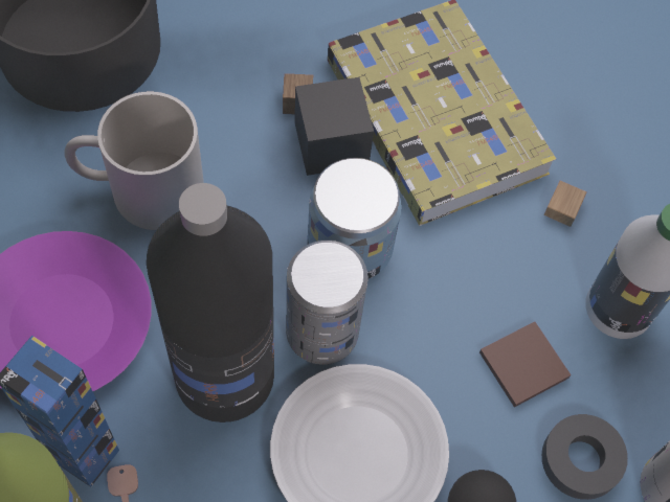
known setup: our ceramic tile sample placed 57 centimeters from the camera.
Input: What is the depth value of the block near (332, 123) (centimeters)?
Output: roughly 102 cm
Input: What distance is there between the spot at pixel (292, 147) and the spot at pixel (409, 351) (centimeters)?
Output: roughly 24 cm
